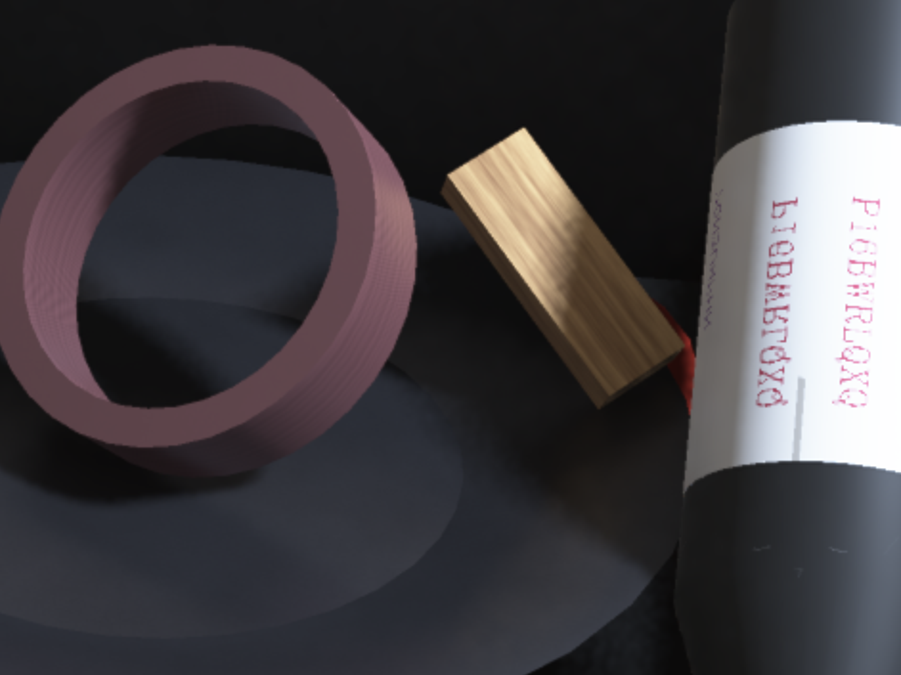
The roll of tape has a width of 3.6 in.
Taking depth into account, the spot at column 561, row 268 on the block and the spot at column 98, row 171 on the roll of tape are 4.3 in apart.
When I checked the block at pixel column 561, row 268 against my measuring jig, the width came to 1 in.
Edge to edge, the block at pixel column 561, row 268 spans 1 in.
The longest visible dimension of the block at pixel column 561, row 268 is 2.6 in.
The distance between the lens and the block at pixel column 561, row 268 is 21.1 in.
